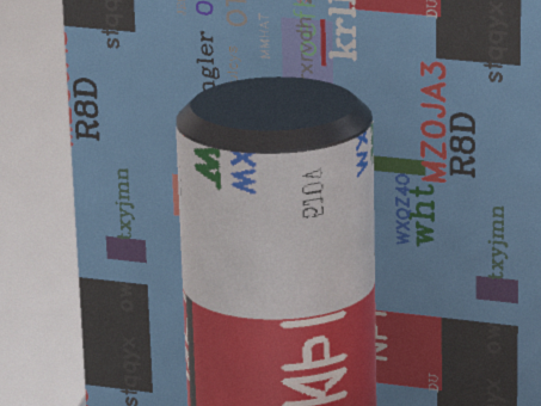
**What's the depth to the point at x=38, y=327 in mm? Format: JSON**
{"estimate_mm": 2532}

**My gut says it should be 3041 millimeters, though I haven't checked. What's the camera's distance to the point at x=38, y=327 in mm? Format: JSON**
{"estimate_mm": 2532}

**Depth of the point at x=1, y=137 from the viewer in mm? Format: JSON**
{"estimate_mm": 3023}

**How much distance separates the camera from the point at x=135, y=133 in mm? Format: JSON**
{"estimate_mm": 825}

